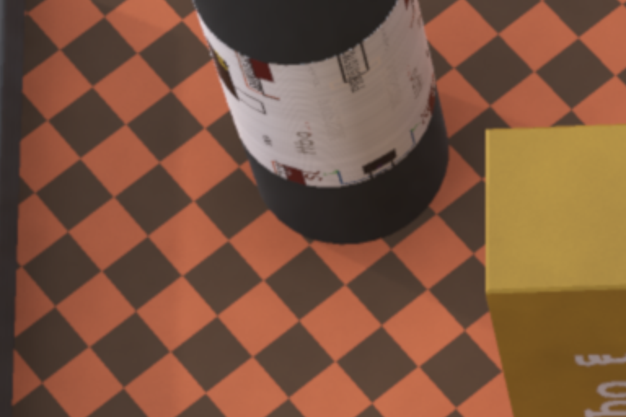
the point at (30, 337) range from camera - 41.2 inches.
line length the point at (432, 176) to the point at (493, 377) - 2.5 inches.
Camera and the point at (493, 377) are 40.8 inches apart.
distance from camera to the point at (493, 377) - 40.8 inches.
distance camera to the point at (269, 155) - 40.1 inches.
